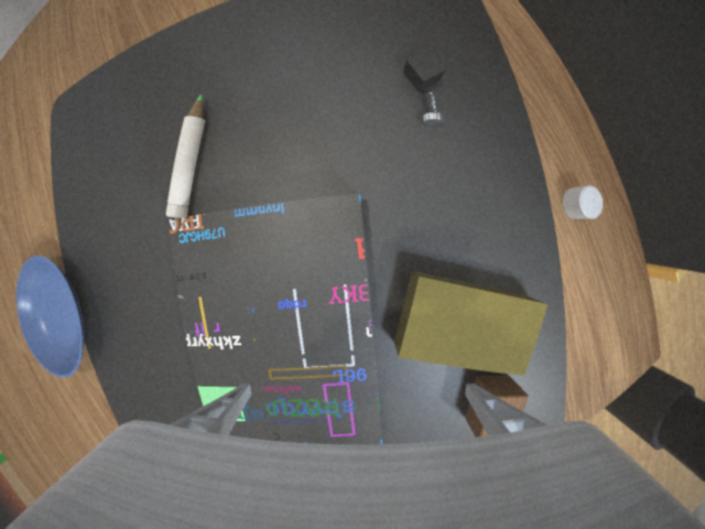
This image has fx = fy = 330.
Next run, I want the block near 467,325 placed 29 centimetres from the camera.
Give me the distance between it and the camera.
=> about 19.9 centimetres
